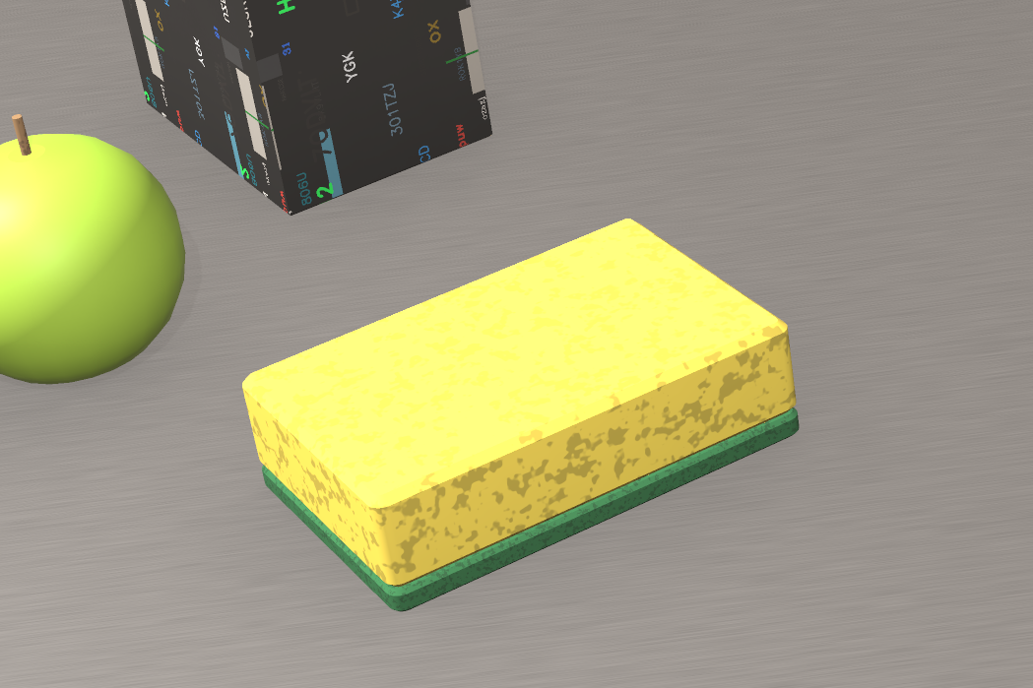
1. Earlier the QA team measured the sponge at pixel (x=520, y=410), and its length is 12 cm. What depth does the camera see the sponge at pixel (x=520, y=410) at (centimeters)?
It's 67 cm away.
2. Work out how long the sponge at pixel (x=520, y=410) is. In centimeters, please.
Based on your figure, 12 cm.
